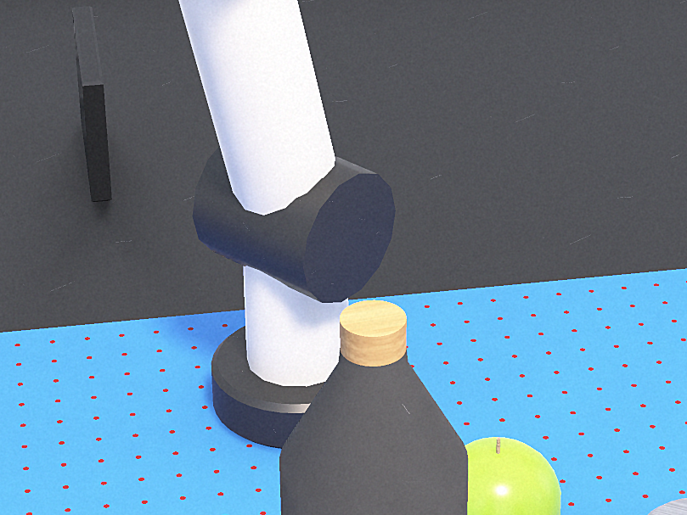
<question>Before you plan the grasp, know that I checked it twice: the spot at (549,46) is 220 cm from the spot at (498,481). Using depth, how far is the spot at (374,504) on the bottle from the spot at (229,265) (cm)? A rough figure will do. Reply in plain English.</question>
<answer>It comes to 193 cm.</answer>
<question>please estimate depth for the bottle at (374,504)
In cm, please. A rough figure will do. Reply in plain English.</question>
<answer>88 cm.</answer>
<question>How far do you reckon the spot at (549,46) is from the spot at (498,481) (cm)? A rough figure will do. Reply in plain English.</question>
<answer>I'll go with the given 220 cm.</answer>
